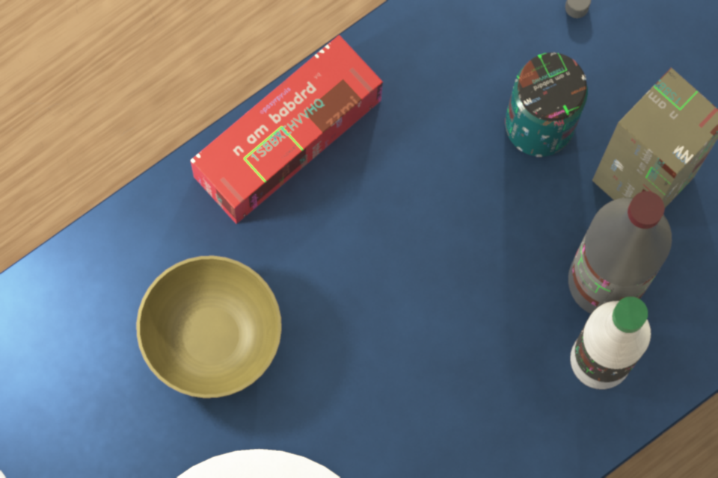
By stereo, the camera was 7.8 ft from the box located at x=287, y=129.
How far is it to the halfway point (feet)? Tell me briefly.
That comes to 3.9 ft.
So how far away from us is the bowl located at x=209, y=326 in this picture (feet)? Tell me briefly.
The camera is 7.9 ft from the bowl located at x=209, y=326.
